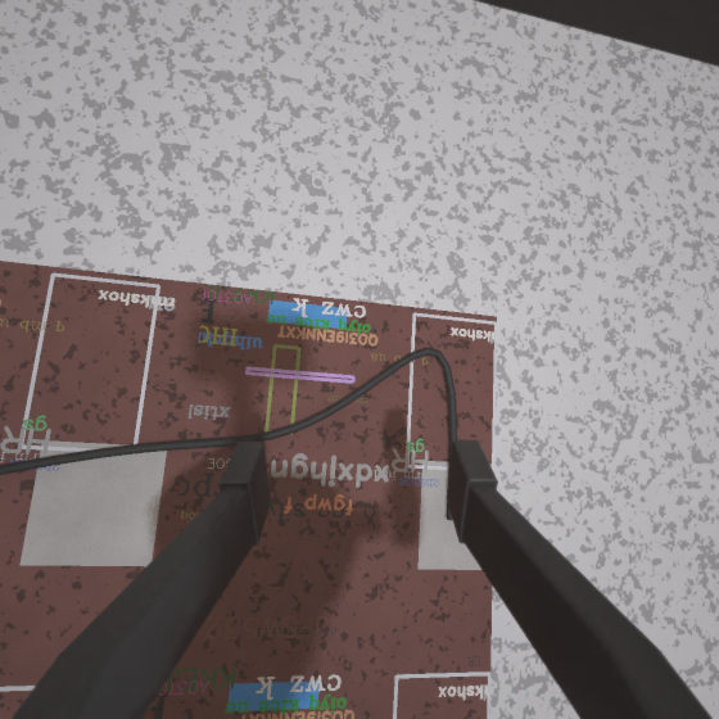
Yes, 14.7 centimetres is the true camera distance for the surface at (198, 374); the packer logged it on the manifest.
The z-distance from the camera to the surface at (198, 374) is 14.7 centimetres.
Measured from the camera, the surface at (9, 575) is 12.9 centimetres away.
